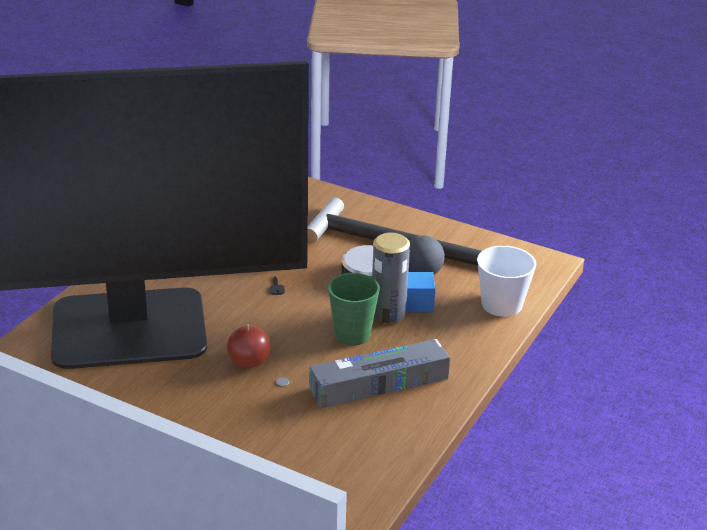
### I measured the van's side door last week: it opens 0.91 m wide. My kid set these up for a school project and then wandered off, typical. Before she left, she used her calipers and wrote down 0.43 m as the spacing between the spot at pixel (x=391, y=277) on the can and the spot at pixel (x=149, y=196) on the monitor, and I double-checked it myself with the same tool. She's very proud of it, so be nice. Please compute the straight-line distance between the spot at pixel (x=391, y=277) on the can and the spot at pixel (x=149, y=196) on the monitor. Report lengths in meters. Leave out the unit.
0.43

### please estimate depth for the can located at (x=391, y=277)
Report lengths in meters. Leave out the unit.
2.12

